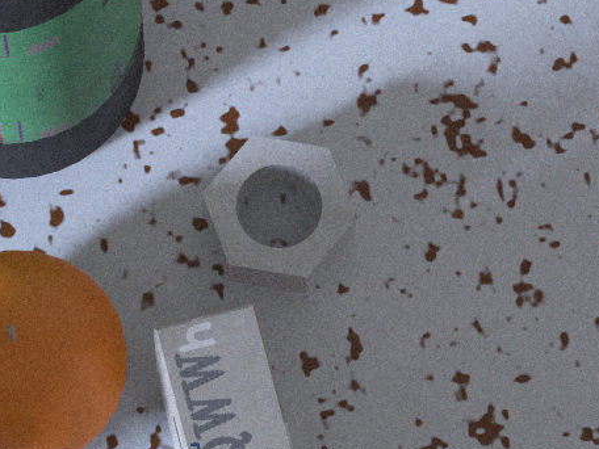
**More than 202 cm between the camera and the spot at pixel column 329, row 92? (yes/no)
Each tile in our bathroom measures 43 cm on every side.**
no

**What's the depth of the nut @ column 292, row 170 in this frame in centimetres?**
148 cm

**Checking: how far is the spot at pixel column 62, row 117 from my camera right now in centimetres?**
144 cm

